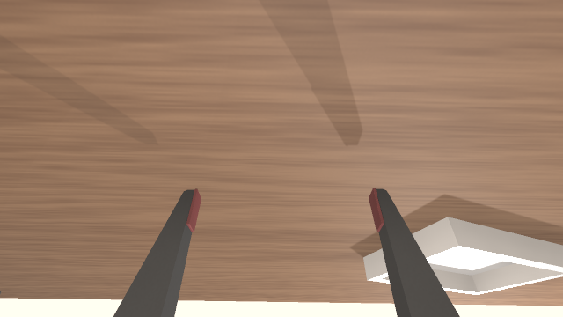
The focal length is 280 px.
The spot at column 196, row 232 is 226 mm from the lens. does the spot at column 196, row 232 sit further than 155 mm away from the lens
yes

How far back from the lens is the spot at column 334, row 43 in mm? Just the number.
95

